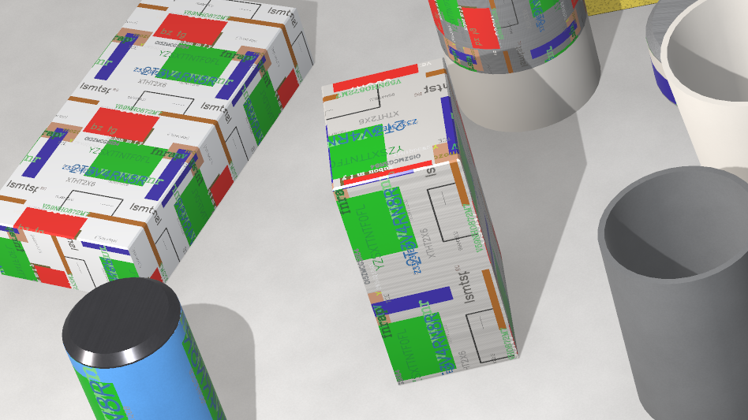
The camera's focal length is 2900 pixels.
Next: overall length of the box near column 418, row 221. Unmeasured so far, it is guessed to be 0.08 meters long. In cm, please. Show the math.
Depth ≈ 134.2 cm
Endpoints: (373, 74), (460, 370)
Apparent size = sqrt((460 - 373)^2 + (370 - 74)^2) = 309 px
Actual size = depth * apparent size / focal length = 134.2 * 309 / 2900 = 14.3 cm
